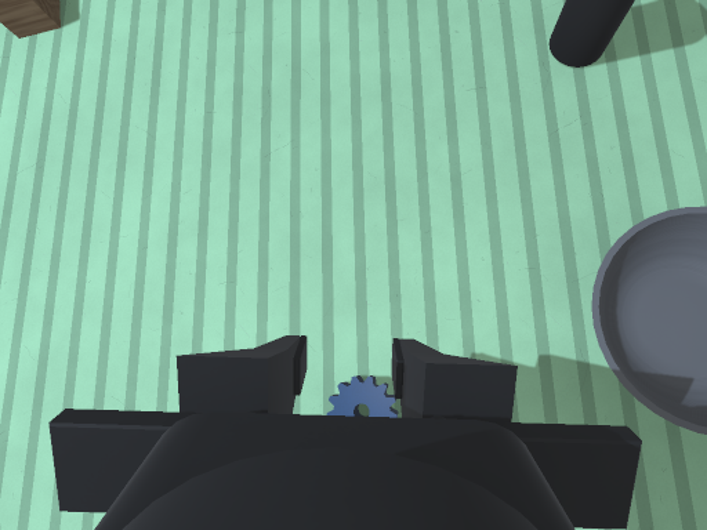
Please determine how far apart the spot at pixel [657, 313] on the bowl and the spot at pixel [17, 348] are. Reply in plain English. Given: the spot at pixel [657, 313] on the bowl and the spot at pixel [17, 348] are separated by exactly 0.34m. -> Straight line: 0.34m.
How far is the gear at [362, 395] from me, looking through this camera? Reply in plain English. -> 0.216m from the camera.
